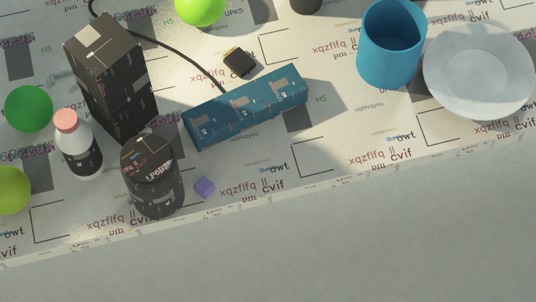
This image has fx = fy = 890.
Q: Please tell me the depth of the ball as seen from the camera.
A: 120.7 cm
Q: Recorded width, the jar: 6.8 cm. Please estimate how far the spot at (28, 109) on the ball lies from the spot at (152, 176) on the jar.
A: 23.9 cm
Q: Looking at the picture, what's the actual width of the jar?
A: 6.8 cm
